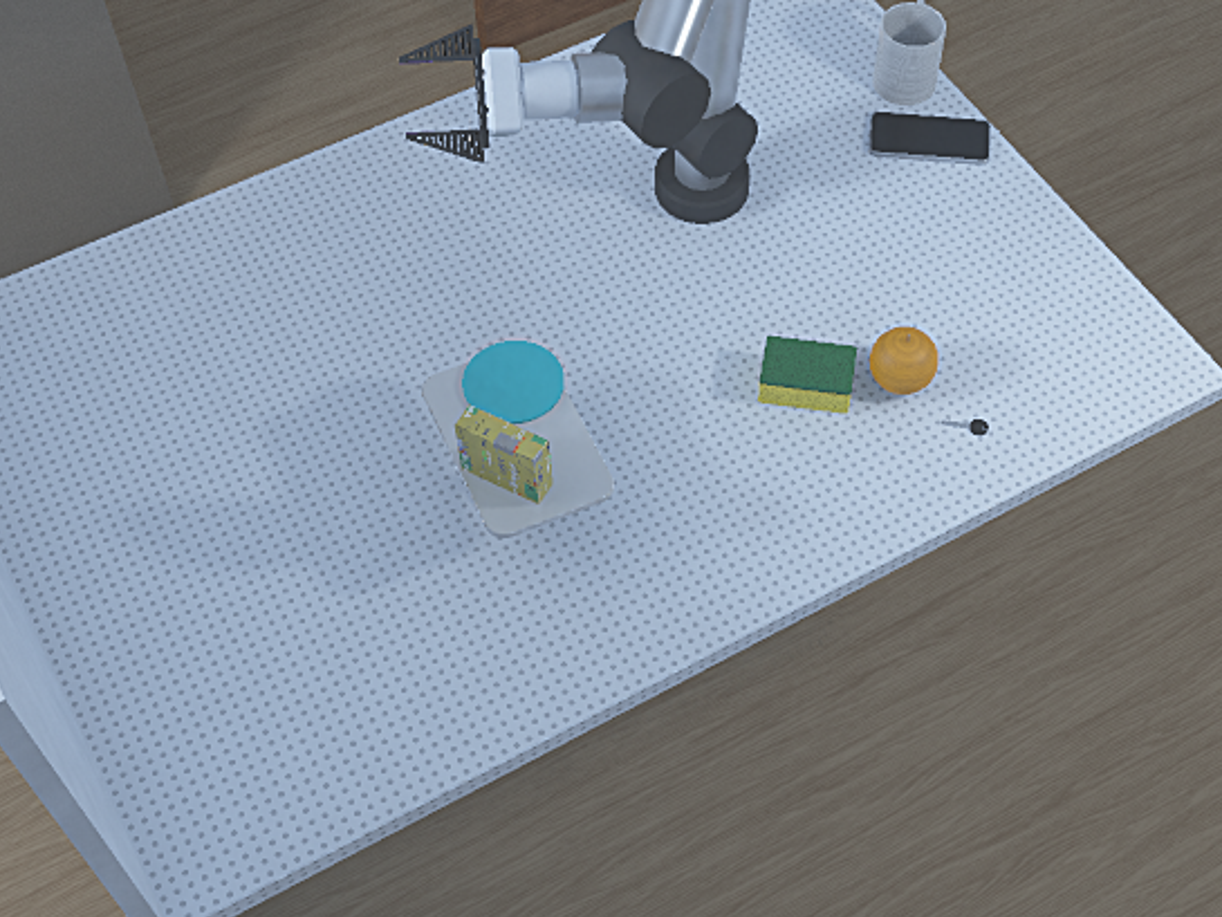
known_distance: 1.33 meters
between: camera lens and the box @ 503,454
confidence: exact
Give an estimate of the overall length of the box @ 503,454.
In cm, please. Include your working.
Depth = 133.0 cm (your figure)
Edges: (456, 432), (550, 475)
Size in pixels = √((550 − 456)² + (475 − 432)²) = 103 px
Focal length ≈ 1780 px
Actual size = depth × size in pixels / focal length = 133.0 × 103 / 1780 = 7.7 cm
